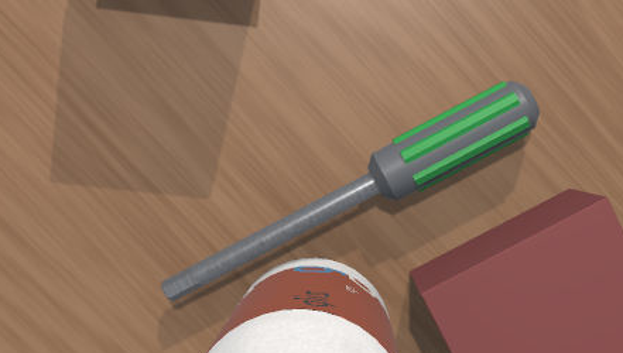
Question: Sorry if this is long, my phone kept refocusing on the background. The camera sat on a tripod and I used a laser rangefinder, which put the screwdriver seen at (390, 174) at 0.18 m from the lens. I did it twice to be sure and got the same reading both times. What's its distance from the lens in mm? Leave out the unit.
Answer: 180

